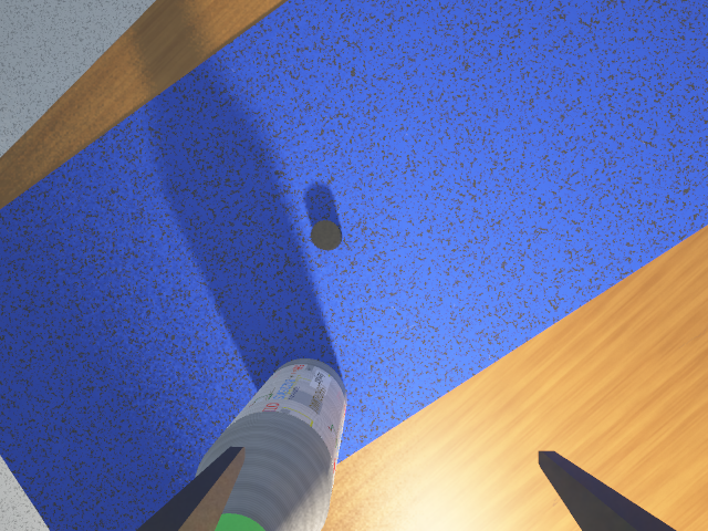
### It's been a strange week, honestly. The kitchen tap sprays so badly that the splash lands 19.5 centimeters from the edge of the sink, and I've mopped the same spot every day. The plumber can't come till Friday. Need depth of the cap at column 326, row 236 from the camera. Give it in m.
0.245

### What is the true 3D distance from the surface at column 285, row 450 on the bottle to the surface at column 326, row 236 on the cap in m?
0.132

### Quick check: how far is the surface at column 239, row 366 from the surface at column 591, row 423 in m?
0.245

